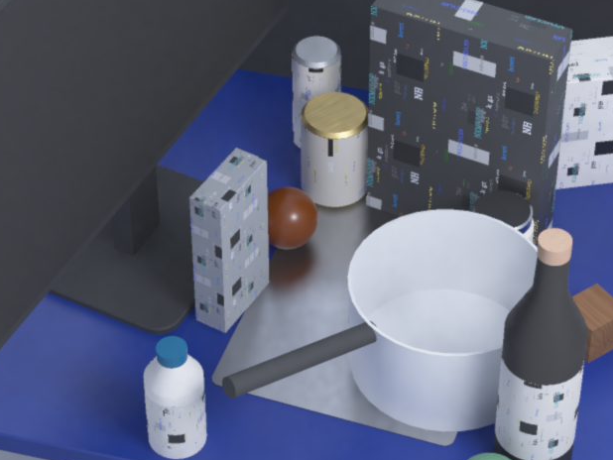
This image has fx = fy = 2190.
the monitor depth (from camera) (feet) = 7
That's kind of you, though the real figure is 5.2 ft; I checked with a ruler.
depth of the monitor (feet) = 5.2
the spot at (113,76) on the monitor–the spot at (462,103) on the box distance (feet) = 0.9
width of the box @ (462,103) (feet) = 0.5
